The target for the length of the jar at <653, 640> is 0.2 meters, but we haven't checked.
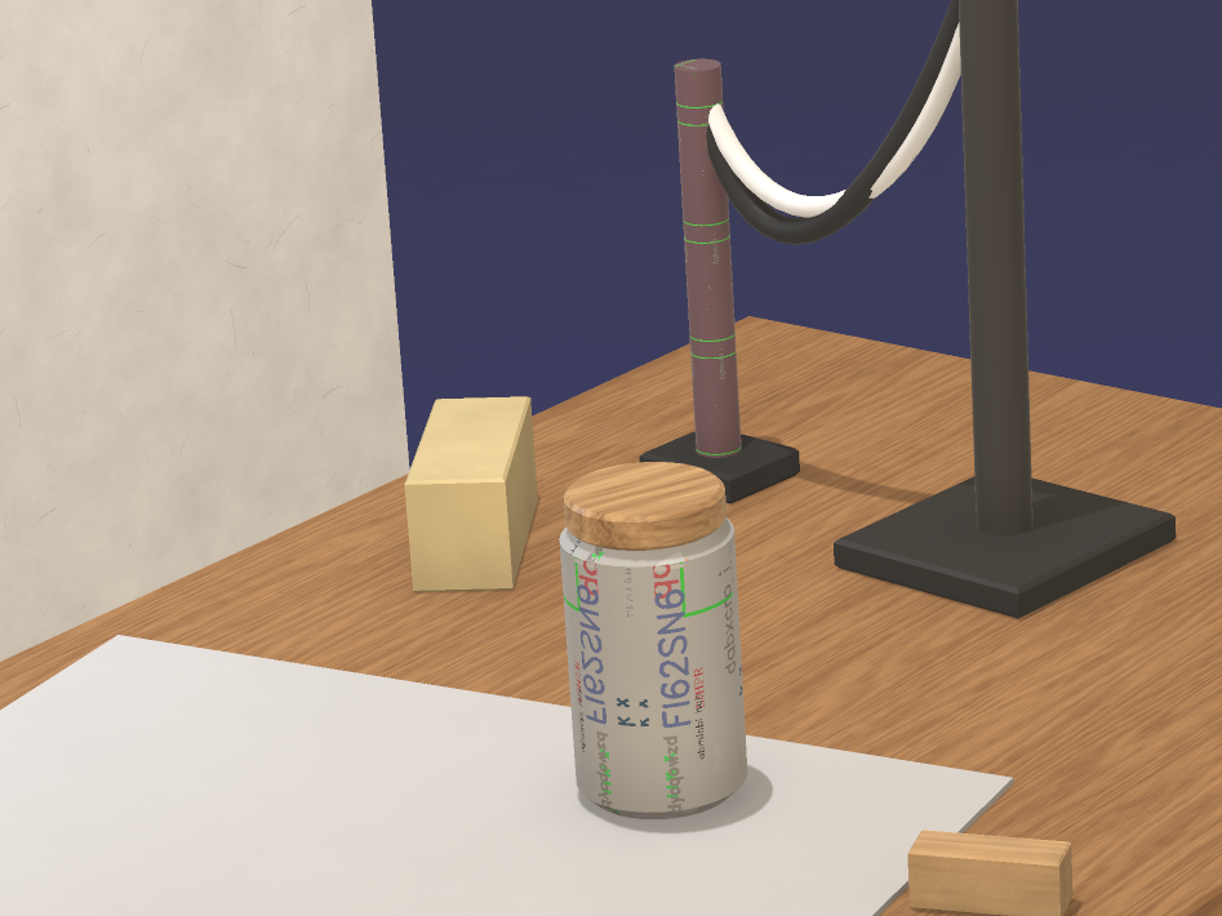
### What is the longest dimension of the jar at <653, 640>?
Approximately 0.15 meters

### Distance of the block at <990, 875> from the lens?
Approximately 1.71 meters

